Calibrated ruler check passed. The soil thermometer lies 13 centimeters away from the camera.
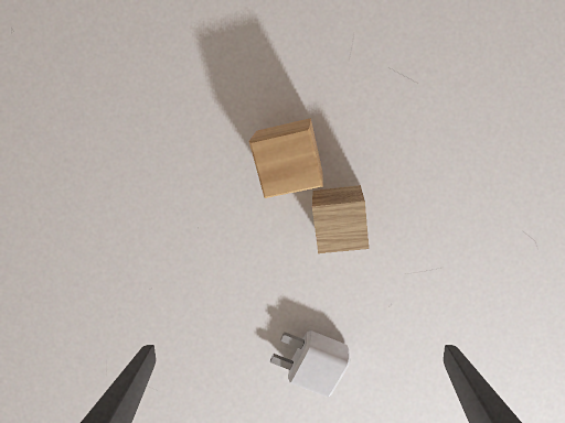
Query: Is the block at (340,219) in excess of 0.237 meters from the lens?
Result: yes
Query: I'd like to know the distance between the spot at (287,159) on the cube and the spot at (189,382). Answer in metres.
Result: 0.224
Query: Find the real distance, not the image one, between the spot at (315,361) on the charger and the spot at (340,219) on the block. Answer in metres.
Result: 0.118
